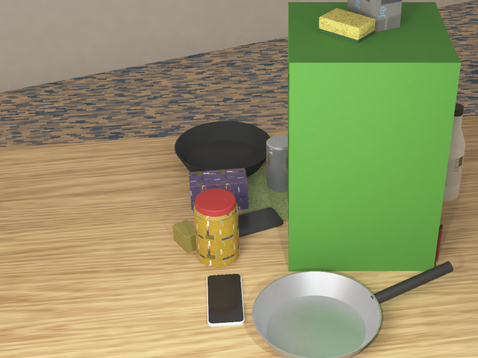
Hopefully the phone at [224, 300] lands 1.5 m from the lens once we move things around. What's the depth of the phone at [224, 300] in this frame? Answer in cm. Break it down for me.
Physical span: about 6.9 cm
Edge pixels: (207, 301), (243, 299)
Span in the image = sqrt((243 - 207)^2 + (301 - 299)^2) = 36 px
Focal length: about 820 px
Depth = focal length * physical span / span in the image = 820 * 6.9 / 36 = 157.2 cm
